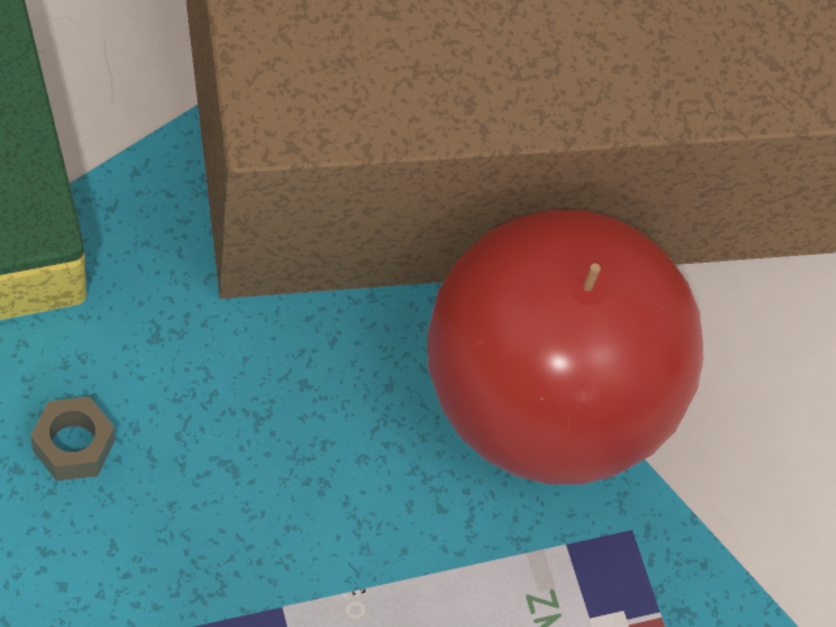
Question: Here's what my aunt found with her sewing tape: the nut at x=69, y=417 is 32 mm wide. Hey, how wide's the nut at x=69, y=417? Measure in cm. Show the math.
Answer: True size = 3.2 cm, as given
There's nothing to calculate: the width is 3.2 cm.
